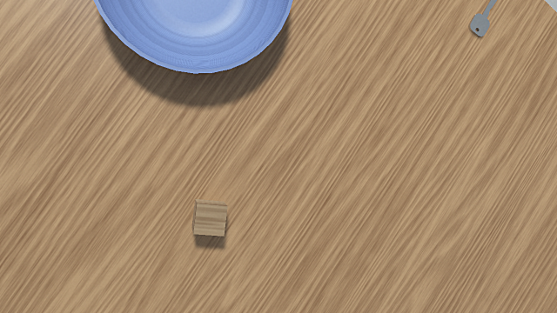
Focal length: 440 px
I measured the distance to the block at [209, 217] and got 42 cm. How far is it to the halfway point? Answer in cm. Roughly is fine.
21
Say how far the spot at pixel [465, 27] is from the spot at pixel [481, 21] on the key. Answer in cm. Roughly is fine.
2
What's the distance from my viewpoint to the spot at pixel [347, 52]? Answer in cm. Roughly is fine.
48
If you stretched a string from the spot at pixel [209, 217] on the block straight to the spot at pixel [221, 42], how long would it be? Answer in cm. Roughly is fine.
17
